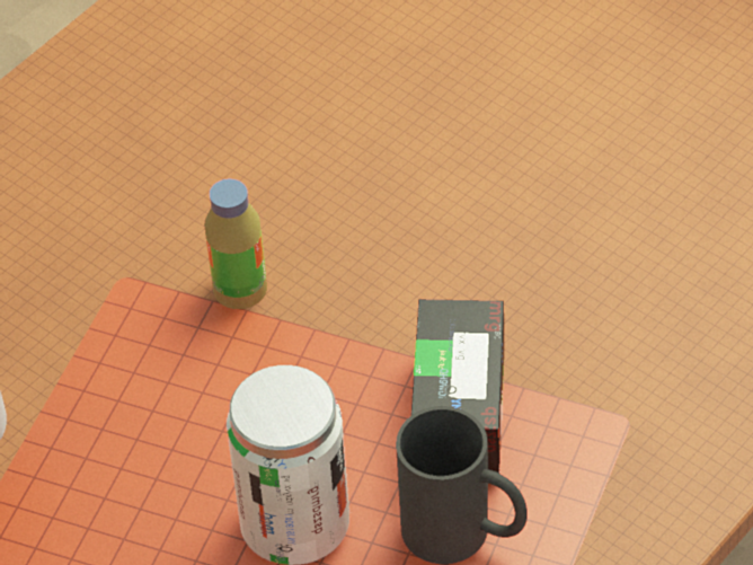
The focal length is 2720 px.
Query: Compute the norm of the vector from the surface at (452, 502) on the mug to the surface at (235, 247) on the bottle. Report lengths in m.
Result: Around 0.31 m, point to point.
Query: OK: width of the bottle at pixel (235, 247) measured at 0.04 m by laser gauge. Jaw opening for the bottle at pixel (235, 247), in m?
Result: I'll go with the given 0.04 m.
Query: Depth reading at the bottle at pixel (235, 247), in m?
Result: Depth: 2.01 m.
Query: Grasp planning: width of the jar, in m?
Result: 0.08 m wide.
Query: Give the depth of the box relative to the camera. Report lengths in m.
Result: The camera is 1.95 m from the box.
